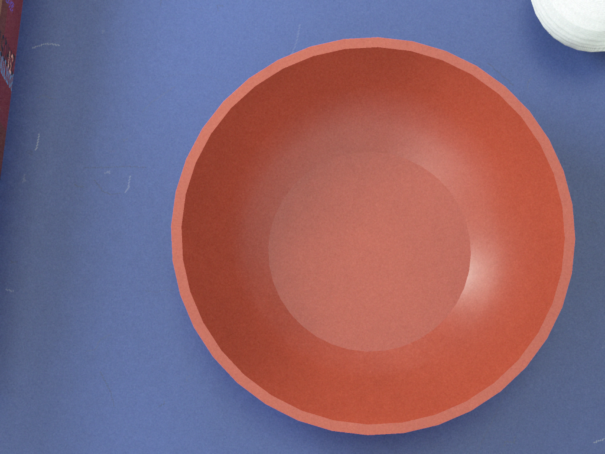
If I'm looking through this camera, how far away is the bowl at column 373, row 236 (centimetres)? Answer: 62.1
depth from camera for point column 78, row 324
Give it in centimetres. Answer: 62
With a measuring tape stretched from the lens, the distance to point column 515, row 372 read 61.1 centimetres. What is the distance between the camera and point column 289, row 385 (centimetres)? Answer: 62.4
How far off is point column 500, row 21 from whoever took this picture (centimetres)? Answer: 66.9
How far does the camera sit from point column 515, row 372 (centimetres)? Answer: 61.1
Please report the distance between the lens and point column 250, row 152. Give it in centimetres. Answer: 64.3
